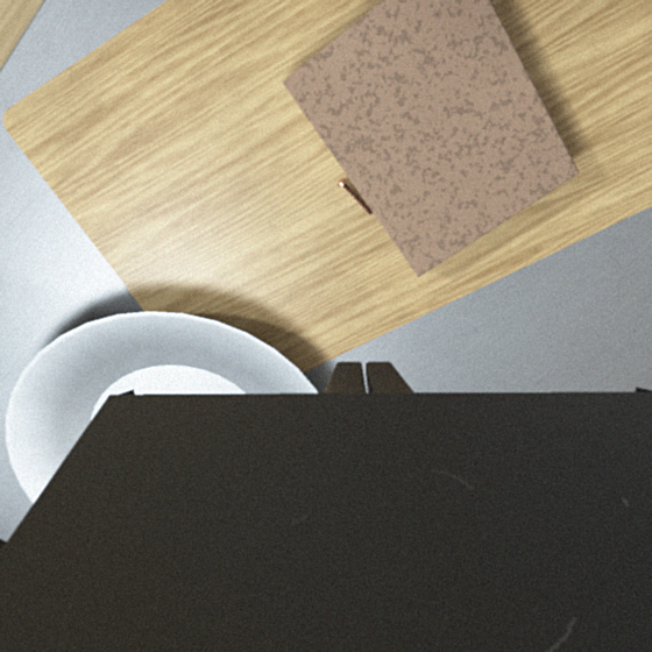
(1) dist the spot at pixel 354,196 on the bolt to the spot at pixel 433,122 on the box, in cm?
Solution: 6.1
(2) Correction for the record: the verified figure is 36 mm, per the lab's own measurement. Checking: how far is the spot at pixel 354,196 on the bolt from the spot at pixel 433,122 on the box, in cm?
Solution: 3.6
